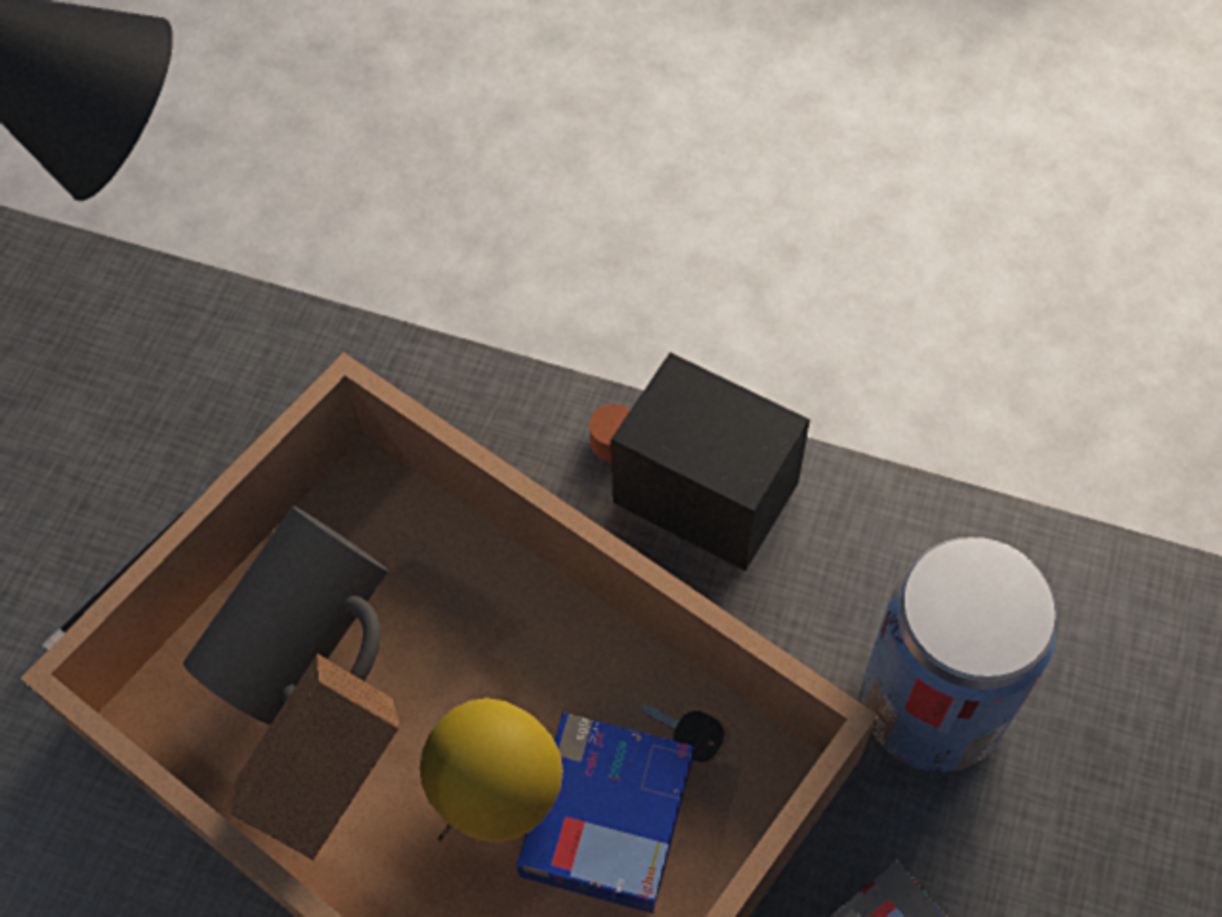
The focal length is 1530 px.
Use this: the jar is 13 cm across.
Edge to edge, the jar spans 13 cm.
